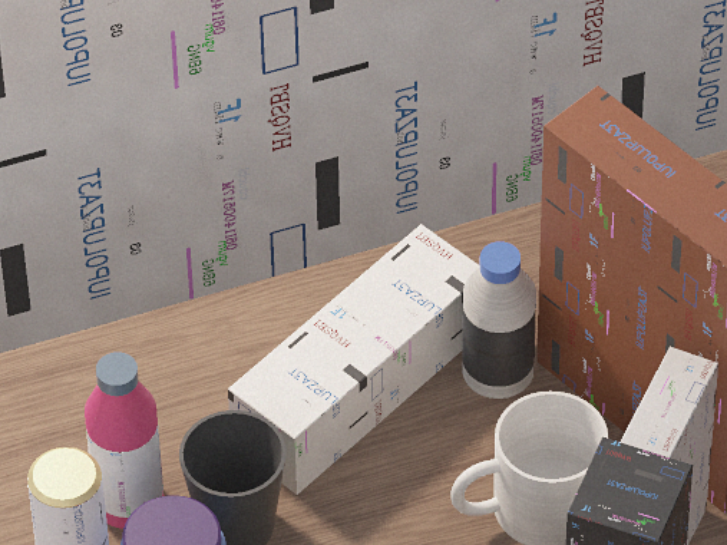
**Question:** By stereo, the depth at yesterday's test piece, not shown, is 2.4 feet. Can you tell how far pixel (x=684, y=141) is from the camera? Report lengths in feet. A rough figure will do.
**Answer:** About 13 feet.

